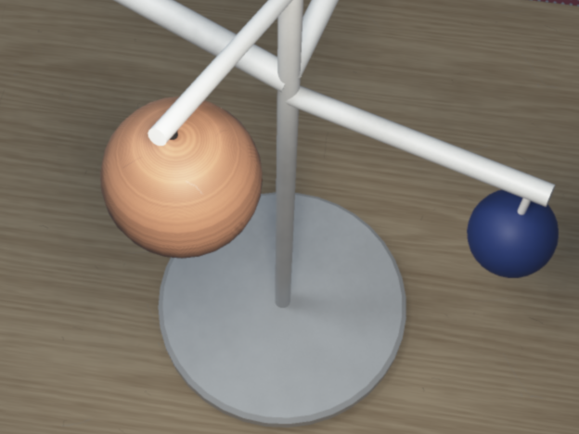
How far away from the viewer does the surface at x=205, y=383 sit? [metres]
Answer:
0.693
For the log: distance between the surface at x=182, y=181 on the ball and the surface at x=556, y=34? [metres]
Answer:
0.523
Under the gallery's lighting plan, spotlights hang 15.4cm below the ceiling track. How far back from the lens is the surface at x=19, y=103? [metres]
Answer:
0.793
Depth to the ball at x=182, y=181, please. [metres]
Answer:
0.371
